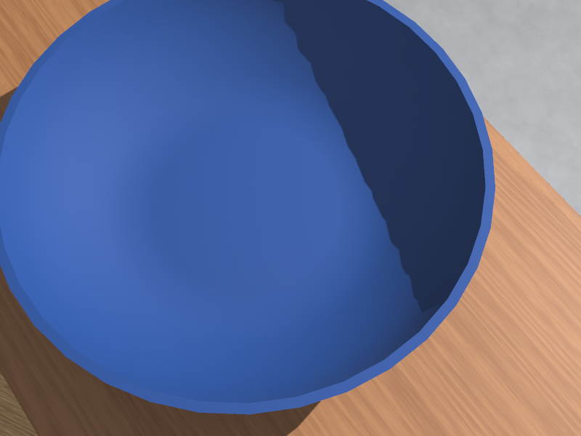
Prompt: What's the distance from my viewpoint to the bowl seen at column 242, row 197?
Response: Roughly 10.9 in

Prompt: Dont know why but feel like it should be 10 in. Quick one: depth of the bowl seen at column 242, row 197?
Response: Roughly 10.9 in

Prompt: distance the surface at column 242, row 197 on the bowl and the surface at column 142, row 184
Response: Roughly 1.4 in

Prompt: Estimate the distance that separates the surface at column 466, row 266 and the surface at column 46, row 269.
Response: Roughly 5 in

